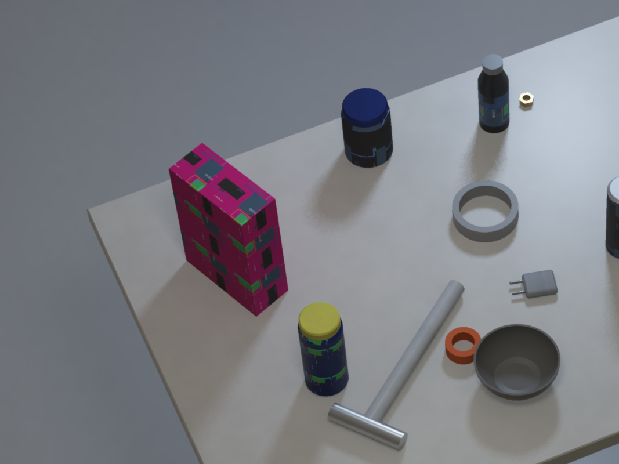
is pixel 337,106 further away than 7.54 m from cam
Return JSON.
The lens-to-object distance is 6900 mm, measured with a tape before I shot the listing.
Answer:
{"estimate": false}
